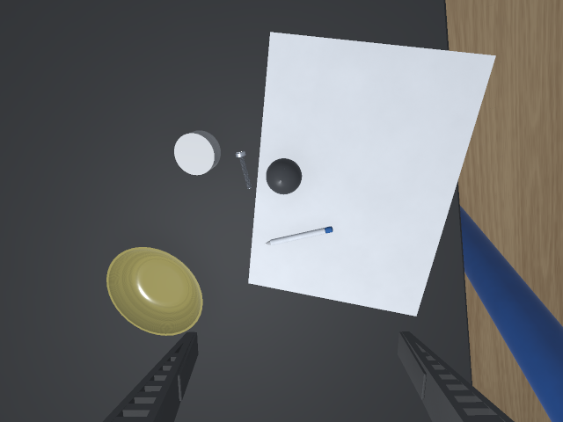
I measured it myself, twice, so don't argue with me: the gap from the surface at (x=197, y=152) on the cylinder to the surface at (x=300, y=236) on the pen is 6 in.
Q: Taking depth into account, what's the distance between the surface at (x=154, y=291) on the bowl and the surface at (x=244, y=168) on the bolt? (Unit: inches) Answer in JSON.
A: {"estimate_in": 9}
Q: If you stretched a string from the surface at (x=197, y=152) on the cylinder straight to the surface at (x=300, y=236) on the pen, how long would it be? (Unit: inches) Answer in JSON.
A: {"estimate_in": 6}
